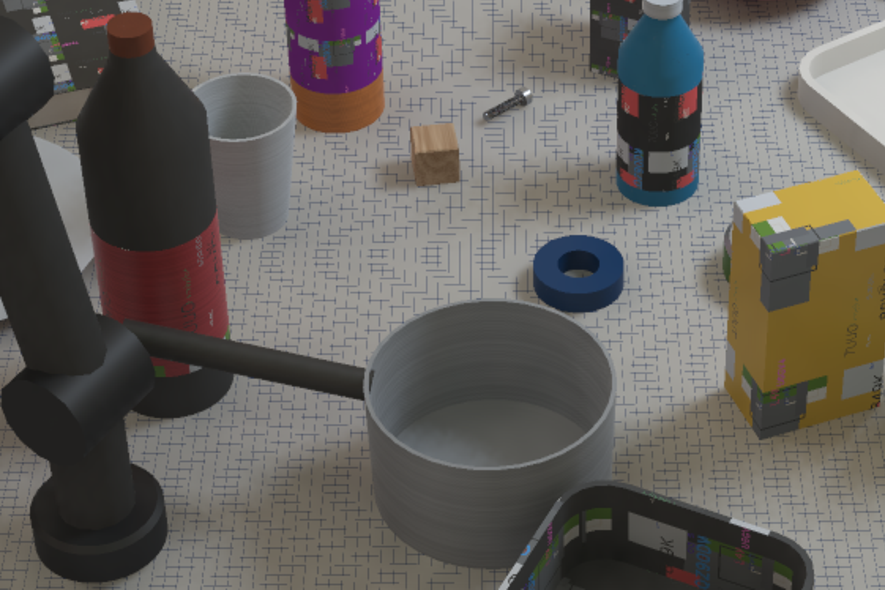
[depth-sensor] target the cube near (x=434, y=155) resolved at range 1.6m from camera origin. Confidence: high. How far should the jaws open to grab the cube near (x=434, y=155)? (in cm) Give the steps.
Depth ≈ 160.0 cm (given)
Opposite edges: (413, 156), (458, 152)
Size in pixels = √((458 − 413)² + (156 − 152)²) = 45 px
Focal length ≈ 2620 px
Actual size = depth × size in pixels ÷ focal length = 160.0 × 45 ÷ 2620 = 2.7 cm
